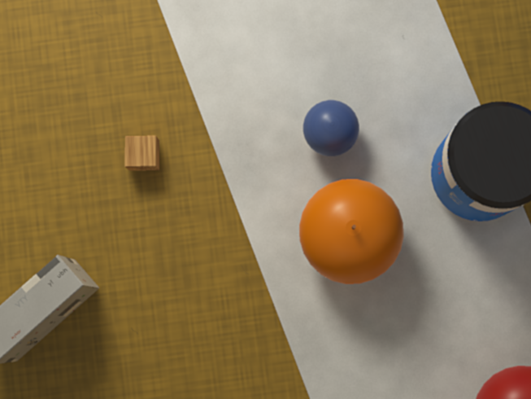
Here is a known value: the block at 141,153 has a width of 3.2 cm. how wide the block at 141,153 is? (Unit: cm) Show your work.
True span ≈ 3.2 cm (given)
No estimate is needed, so the answer is 3.2 cm.
